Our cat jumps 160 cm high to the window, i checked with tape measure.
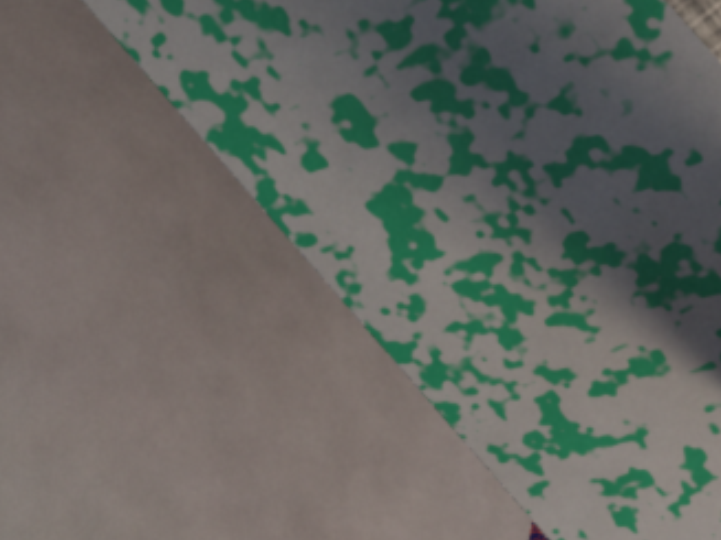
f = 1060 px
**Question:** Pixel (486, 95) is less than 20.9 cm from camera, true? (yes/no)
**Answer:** No.

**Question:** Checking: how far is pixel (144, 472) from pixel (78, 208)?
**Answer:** Approx. 10.5 cm.

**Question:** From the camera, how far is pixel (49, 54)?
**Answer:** Approx. 44.1 cm.

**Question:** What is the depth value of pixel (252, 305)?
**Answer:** Approx. 47.4 cm.

